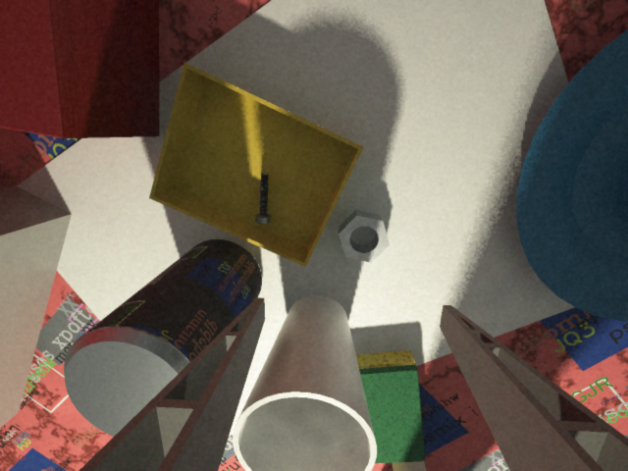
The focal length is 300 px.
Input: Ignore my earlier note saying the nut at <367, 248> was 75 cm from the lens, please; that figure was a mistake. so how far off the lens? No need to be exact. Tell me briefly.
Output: Depth: 22 cm.
